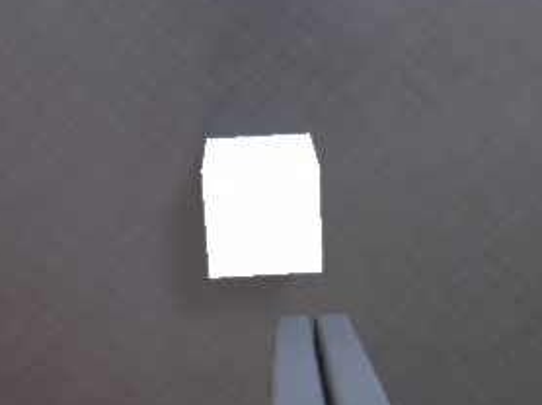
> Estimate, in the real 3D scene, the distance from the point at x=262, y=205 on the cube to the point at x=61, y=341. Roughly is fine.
9 cm.
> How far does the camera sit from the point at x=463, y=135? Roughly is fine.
24 cm.
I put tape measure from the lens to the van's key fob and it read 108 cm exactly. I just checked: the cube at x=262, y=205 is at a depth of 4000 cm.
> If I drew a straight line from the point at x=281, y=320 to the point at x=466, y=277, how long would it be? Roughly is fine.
13 cm.
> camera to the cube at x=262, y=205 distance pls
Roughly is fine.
That 4000 cm doesn't fit this picture. I'd estimate 21 cm.
